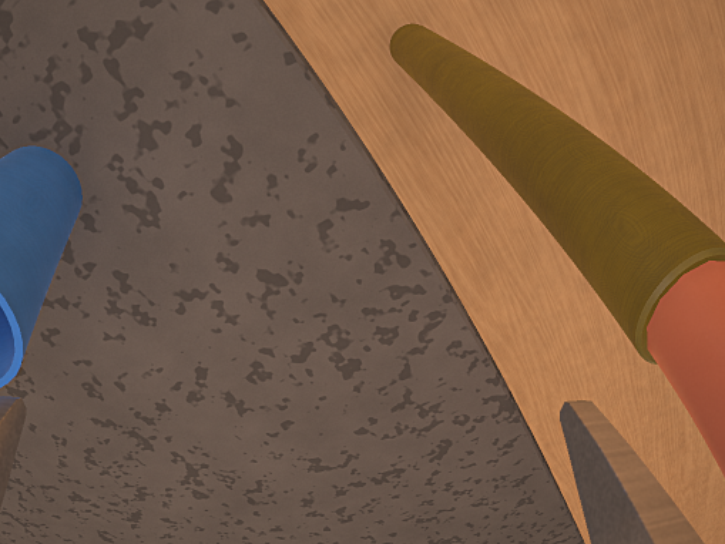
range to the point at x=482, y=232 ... 119.9 cm
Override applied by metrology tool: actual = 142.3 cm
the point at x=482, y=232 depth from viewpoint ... 142.3 cm
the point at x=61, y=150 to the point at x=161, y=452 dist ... 25.4 cm
